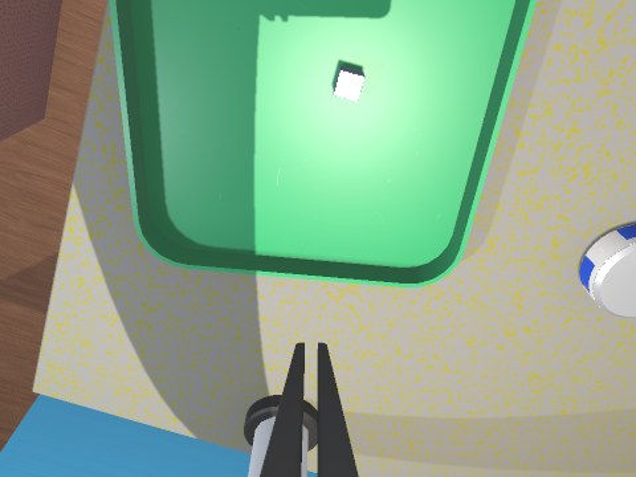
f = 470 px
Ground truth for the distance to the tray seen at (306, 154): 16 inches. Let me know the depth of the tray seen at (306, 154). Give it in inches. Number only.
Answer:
16
